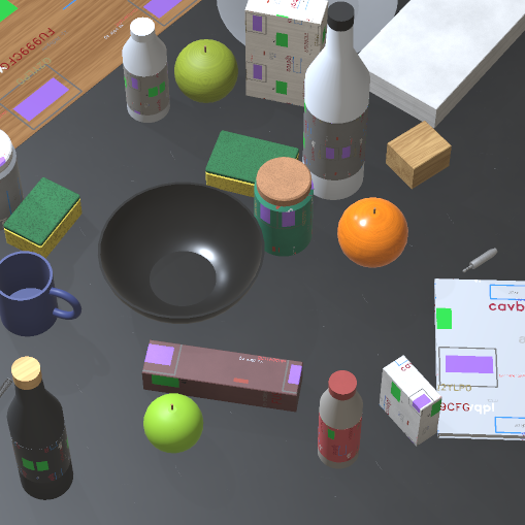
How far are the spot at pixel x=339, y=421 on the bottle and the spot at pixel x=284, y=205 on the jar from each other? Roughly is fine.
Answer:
It comes to 0.3 m.
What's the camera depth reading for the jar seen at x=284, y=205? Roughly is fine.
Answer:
2.2 m from the camera.
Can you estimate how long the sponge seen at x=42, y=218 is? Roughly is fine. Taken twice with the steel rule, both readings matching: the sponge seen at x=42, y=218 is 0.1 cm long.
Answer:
It looks closer to 0.1 m, so I'd double-check that 0.1 cm.
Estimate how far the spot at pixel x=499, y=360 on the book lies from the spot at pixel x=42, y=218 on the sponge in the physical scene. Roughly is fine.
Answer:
approx 0.6 m
